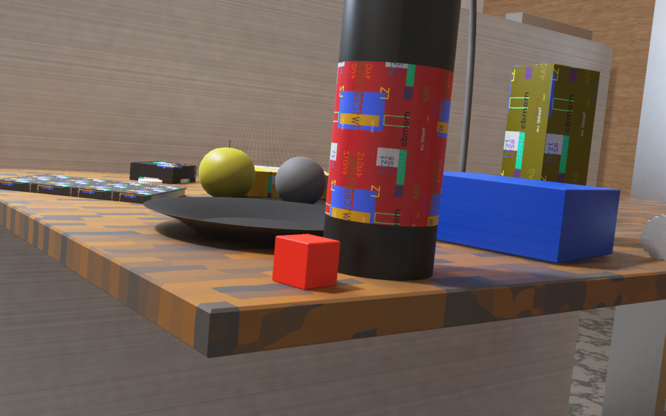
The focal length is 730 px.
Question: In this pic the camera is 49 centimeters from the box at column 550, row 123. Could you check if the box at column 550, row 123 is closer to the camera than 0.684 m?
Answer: Yep

